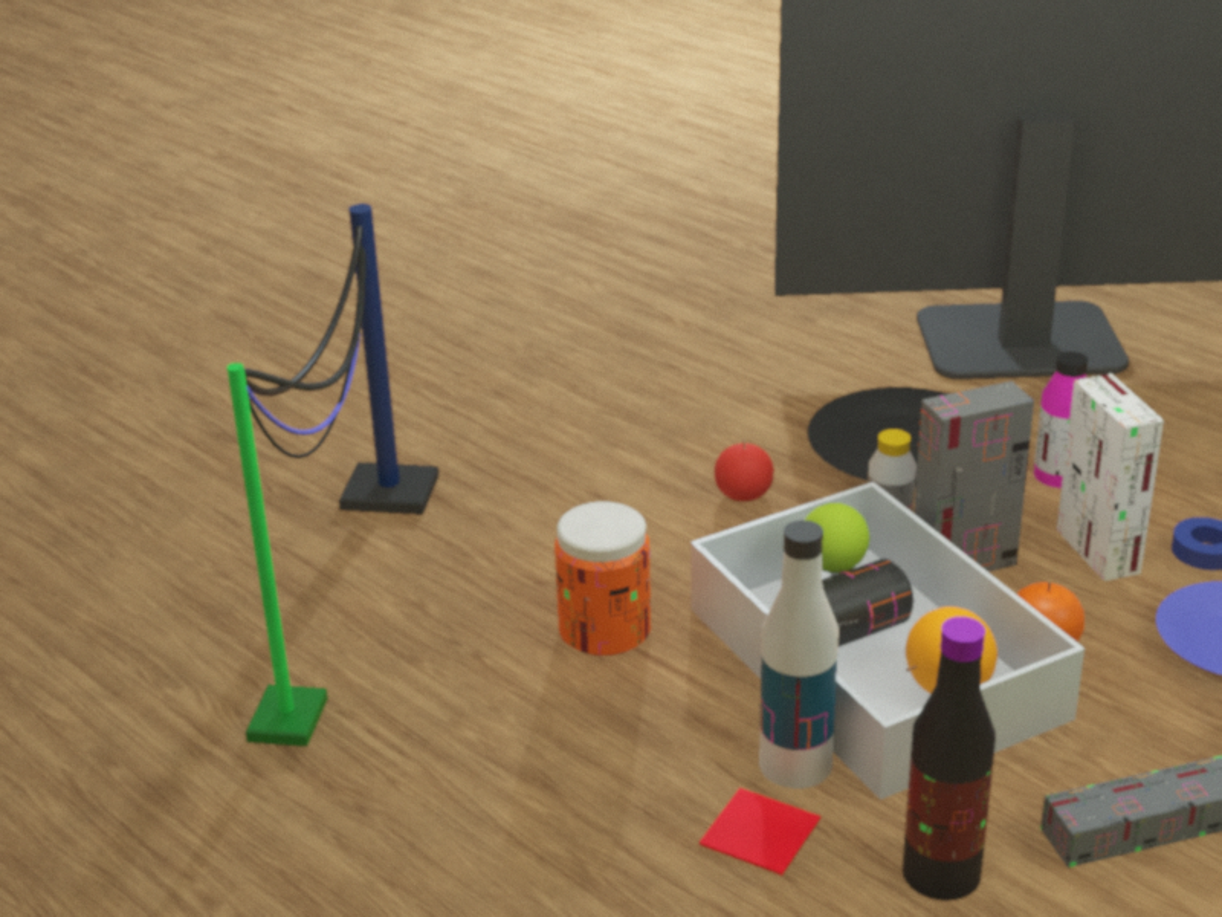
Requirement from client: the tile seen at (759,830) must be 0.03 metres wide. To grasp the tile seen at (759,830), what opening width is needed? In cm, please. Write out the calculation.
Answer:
Depth ≈ 146.0 cm
Opposite edges: (719, 815), (801, 845)
Apparent size = √((801 − 719)² + (845 − 815)²) = 87 px
Focal length ≈ 1860 px
Physical size = depth × apparent size / focal length = 146.0 × 87 / 1860 = 6.8 cm
